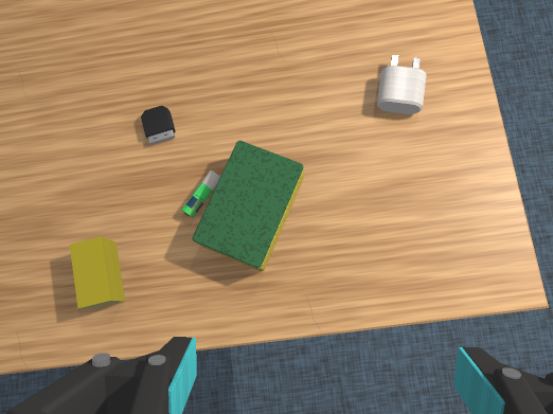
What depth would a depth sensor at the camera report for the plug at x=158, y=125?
~44.9 centimeters
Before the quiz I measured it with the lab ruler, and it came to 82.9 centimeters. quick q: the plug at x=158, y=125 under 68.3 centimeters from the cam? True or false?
False
